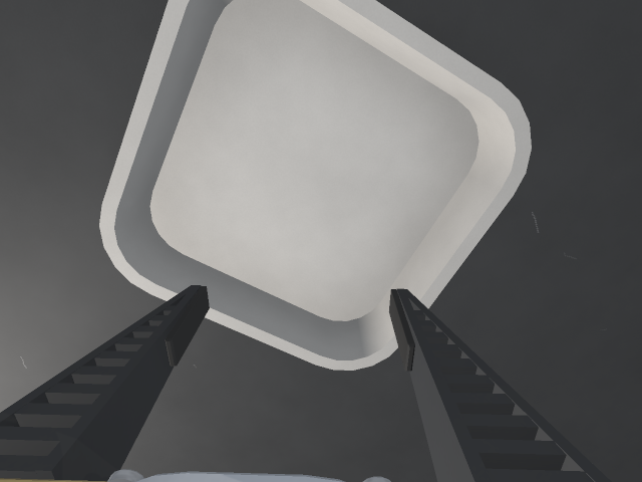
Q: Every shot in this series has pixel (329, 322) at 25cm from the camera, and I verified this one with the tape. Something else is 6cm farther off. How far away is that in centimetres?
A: 31cm
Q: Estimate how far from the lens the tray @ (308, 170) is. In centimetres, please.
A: ~21.5cm
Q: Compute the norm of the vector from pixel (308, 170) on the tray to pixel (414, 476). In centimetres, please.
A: ~29cm
